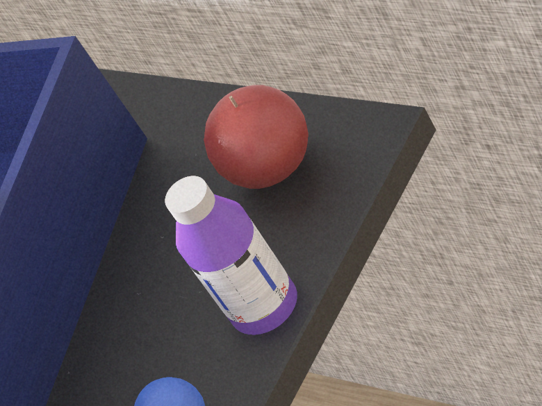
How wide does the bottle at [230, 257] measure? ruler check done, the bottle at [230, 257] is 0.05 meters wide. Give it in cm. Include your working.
Real span ~ 5.0 cm (as stated)
So the width is 5.0 cm.
